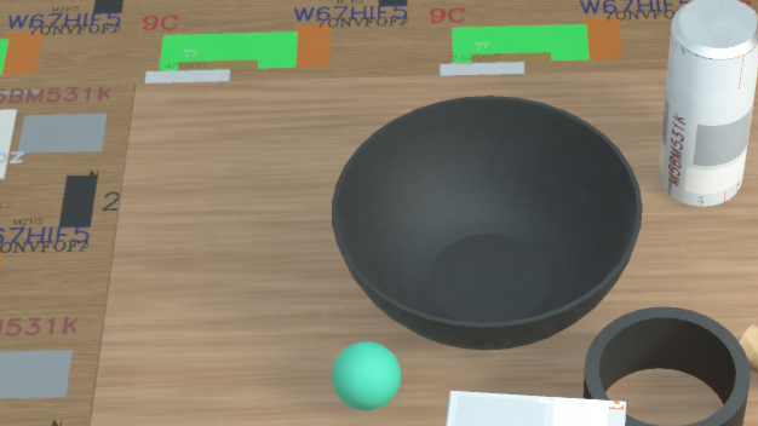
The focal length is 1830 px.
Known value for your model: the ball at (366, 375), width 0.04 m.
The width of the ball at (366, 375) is 0.04 m.
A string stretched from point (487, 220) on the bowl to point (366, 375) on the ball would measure 0.167 m.
